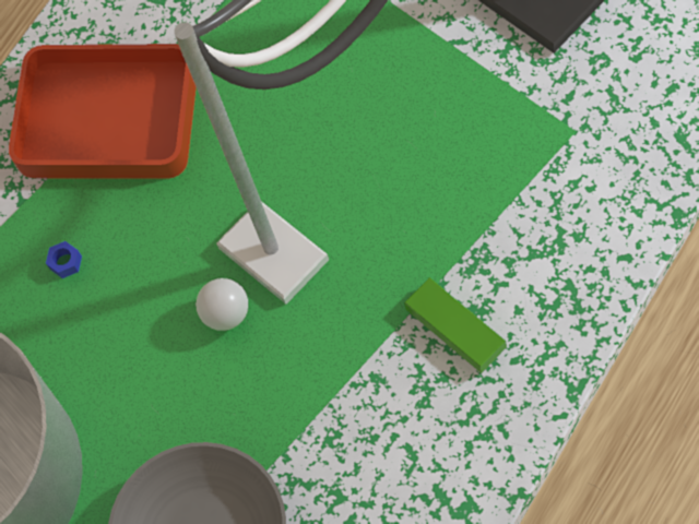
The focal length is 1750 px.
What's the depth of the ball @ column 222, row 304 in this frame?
Approx. 1.42 m
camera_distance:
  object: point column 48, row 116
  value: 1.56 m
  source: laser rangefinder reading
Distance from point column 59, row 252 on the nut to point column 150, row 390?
Approx. 0.15 m
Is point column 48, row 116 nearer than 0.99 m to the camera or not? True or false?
False
